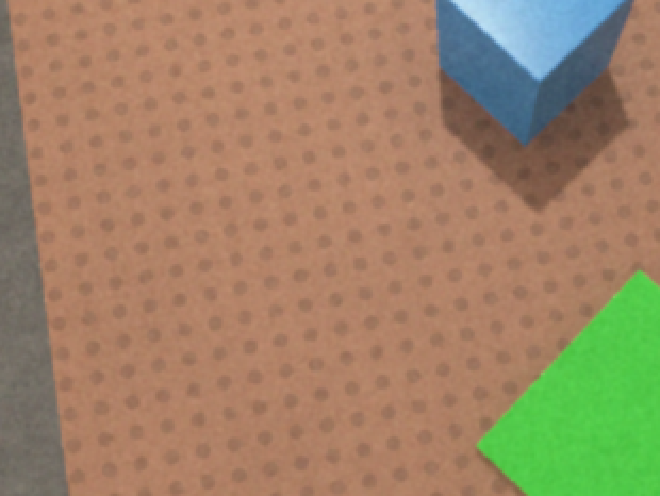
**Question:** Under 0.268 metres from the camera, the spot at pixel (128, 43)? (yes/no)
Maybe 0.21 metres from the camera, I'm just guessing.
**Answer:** No.

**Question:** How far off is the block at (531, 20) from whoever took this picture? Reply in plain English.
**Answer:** 0.235 metres from the camera.

